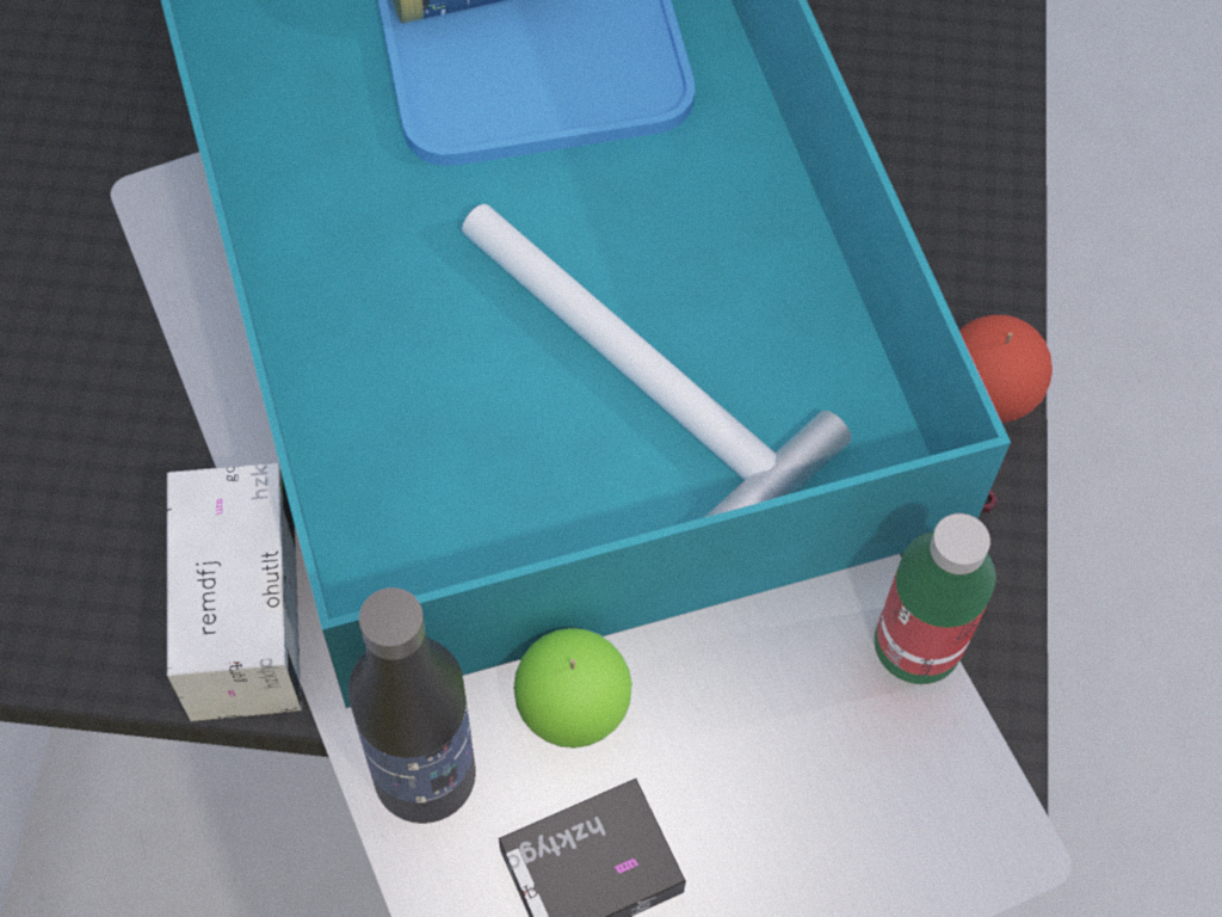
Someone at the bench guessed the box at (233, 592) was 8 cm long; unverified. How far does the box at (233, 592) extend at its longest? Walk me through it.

Depth ≈ 110.0 cm
Edge pixels: (226, 468), (235, 715)
Apparent size = √((235 - 226)² + (715 - 468)²) = 247 px
Focal length ≈ 1880 px
Real size = depth × apparent size / focal length = 110.0 × 247 / 1880 = 14.5 cm
